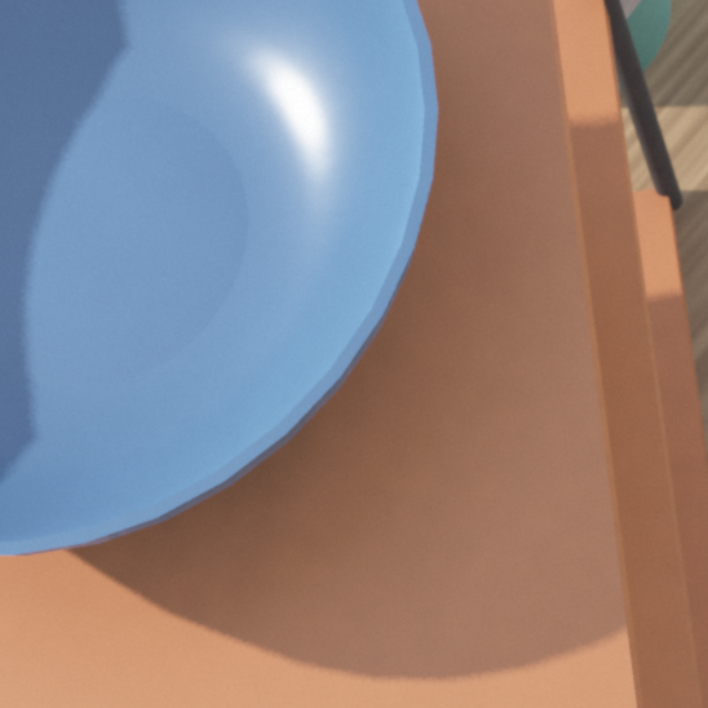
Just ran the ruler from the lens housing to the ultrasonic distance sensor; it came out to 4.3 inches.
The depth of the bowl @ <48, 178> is 26.4 inches.
